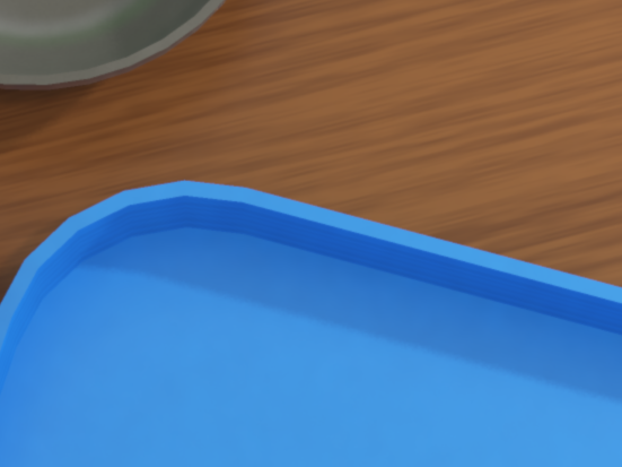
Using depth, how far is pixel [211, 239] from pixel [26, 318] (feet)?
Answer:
0.2 ft or so.
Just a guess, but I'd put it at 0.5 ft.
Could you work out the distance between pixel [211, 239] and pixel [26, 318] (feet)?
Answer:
Looks like 0.2 ft.
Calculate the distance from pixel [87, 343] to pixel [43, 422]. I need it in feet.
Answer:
I'd say 0.1 ft.
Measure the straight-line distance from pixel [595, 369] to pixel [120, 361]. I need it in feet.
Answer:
Around 0.5 ft, point to point.
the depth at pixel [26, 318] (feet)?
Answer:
That's 4.4 ft.
